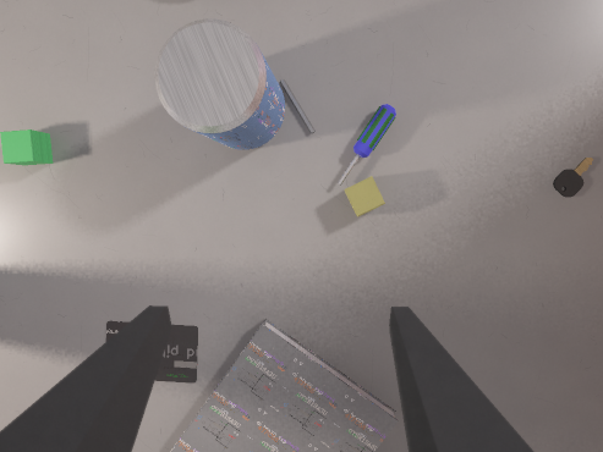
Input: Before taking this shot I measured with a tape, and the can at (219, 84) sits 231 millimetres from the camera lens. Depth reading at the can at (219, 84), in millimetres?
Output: 231 millimetres.
